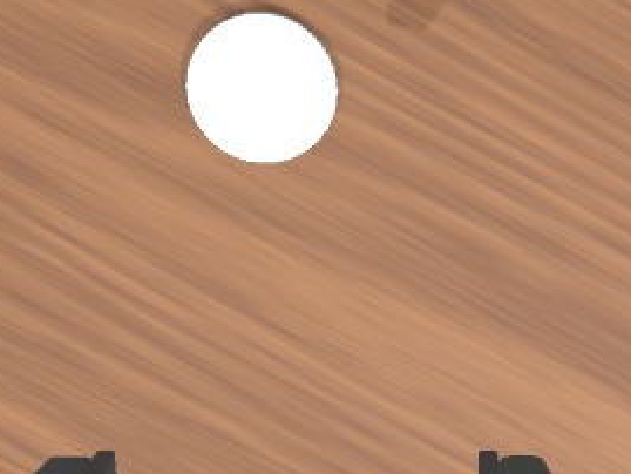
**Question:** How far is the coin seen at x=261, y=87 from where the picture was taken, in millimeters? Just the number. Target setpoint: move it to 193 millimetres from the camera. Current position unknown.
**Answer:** 183

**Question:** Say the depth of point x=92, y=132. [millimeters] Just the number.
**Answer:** 192

